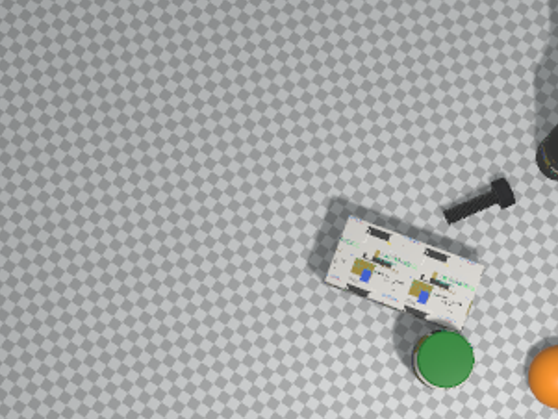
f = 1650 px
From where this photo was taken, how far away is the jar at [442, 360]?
1.89 metres
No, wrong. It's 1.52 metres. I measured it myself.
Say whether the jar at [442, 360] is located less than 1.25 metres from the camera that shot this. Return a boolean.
false
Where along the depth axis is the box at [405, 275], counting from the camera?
1.57 metres
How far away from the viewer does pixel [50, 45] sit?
1.65 metres
